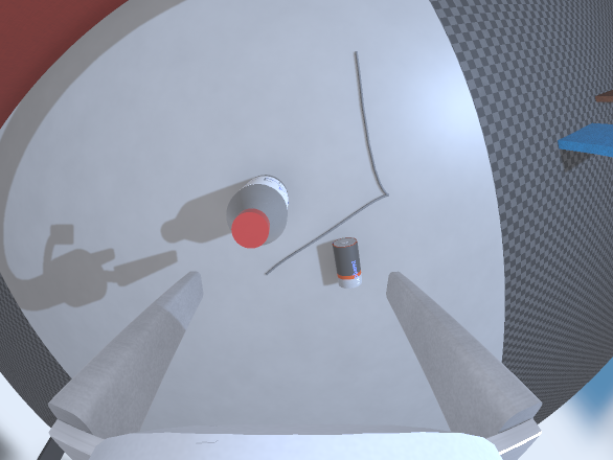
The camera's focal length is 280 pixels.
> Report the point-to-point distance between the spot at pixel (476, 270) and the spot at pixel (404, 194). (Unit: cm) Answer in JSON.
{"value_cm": 19.8}
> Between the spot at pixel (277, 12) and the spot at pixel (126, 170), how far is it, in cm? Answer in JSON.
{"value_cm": 29.7}
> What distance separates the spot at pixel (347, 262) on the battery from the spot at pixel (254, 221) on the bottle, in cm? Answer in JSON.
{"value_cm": 17.1}
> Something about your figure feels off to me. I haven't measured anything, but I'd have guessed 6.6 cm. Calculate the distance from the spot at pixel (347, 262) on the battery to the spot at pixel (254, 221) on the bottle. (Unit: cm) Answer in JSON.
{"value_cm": 17.1}
